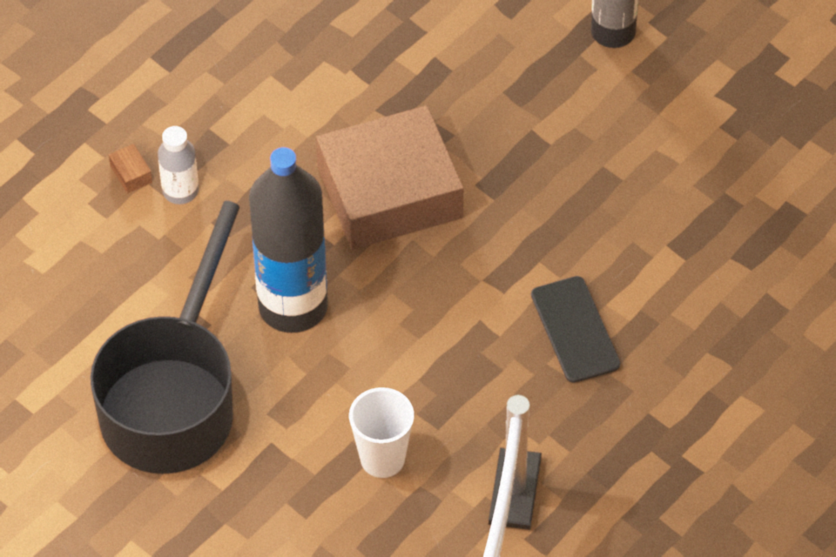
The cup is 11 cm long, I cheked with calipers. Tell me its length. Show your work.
Physical span ~ 11.0 cm, as given
No estimate is needed, so the answer is 11.0 cm.
